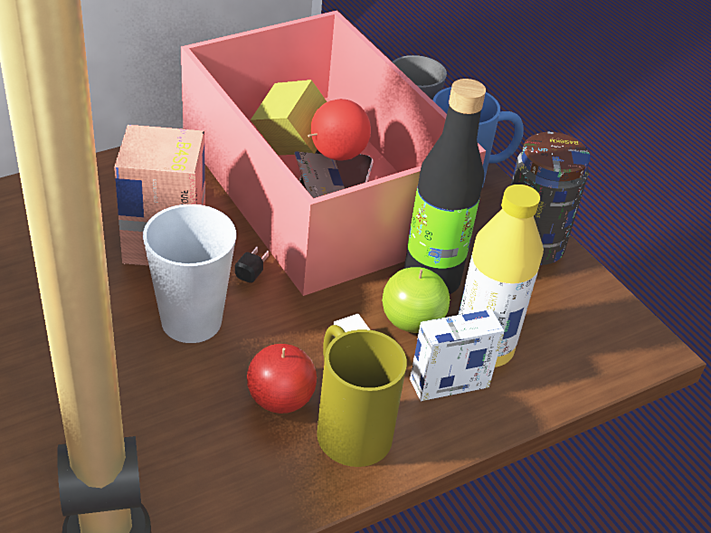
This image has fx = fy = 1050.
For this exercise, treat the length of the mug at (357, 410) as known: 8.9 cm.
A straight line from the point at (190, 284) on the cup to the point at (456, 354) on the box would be 18.3 cm long.
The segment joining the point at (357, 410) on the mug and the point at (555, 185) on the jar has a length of 24.8 cm.
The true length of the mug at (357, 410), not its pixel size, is 8.9 cm.
